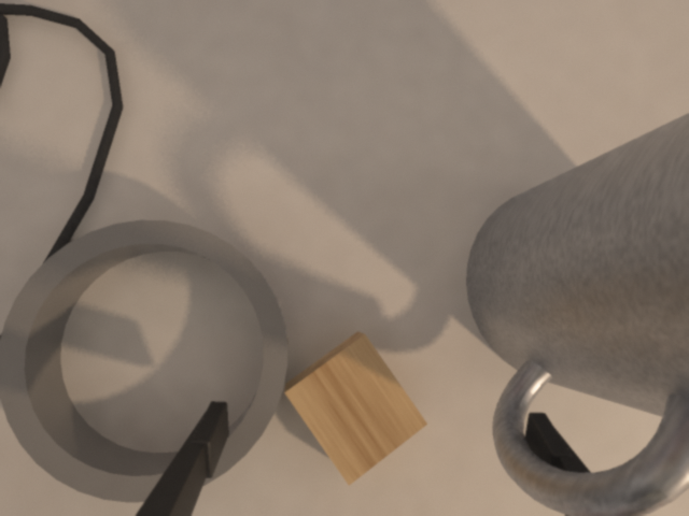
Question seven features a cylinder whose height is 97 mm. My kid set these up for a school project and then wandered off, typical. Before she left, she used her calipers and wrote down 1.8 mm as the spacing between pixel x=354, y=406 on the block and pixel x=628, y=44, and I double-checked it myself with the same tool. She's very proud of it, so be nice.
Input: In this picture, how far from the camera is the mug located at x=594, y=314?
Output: roughly 115 mm
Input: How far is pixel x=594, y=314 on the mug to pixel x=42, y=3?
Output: roughly 227 mm
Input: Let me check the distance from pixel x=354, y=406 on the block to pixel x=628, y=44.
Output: About 204 mm, going by the photo. Is 1.8 mm a typo?
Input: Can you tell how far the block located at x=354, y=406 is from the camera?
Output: roughly 166 mm
